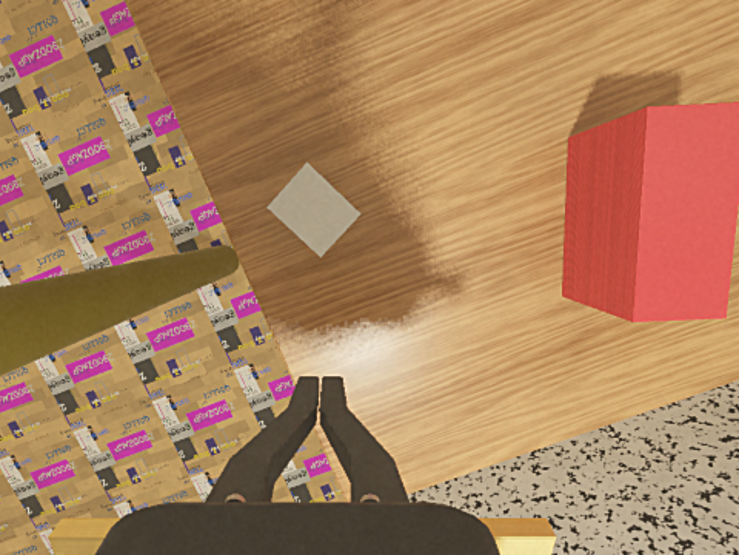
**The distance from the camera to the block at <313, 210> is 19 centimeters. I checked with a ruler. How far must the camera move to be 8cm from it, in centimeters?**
11cm.

